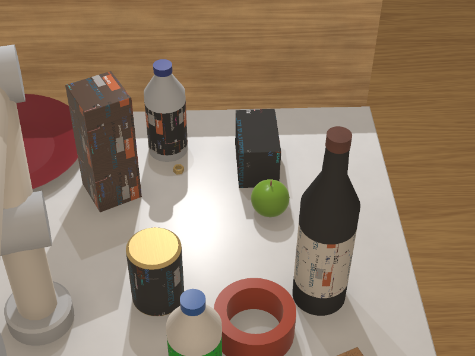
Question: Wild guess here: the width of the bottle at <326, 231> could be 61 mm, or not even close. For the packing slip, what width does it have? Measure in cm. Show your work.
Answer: Depth ~ 100.1 cm
Opposite edges: (299, 218), (356, 223)
Span in the image = sqrt((356 - 299)**2 + (223 - 218)**2) = 57 px
Focal length ~ 790 px
Physical span = depth * span in the image / focal length = 100.1 * 57 / 790 = 7.2 cm
